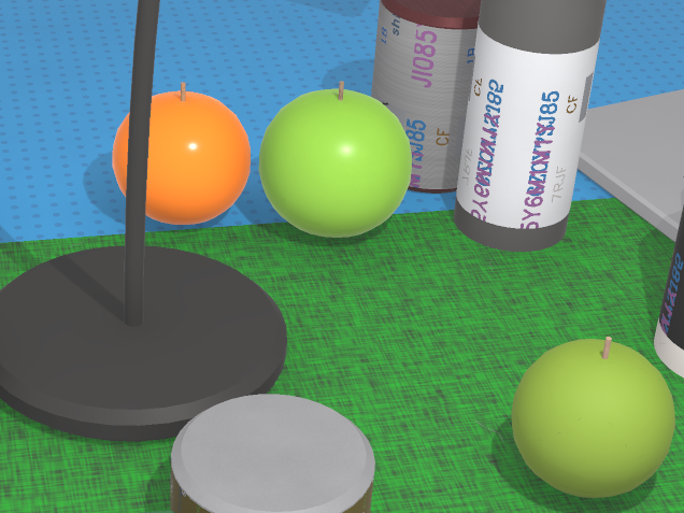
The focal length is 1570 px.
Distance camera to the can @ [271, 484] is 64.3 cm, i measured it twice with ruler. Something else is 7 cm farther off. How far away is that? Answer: 71.3 cm.
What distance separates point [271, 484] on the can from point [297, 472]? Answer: 1.3 cm.
